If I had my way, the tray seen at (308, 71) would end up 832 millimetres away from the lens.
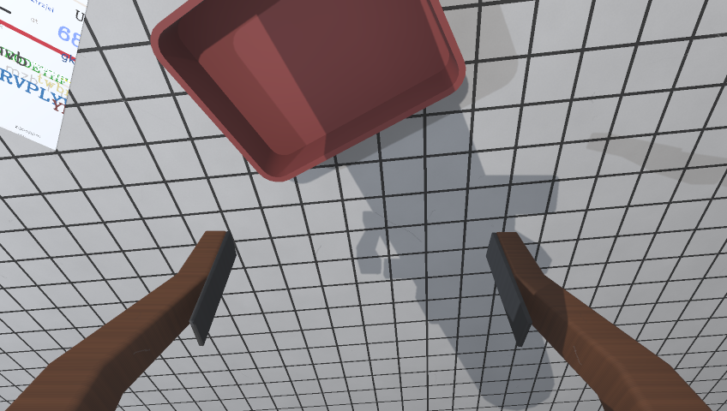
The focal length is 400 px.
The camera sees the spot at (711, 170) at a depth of 274 millimetres.
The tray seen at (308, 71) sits 225 millimetres from the camera.
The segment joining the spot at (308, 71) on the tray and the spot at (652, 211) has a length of 269 millimetres.
